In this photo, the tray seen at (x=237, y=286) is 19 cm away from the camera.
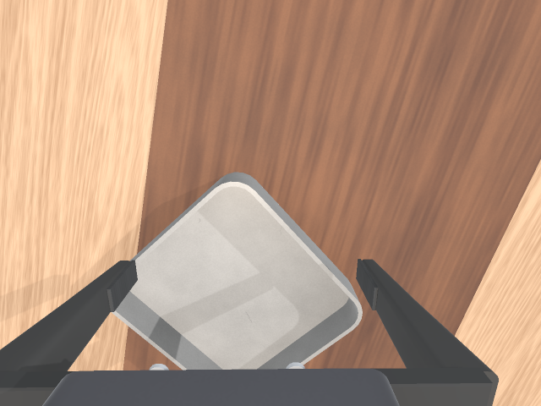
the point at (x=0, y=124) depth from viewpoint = 16.4 cm
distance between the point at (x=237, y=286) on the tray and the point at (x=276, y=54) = 12.9 cm
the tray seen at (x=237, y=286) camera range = 19 cm
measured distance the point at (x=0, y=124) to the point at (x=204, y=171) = 10.7 cm
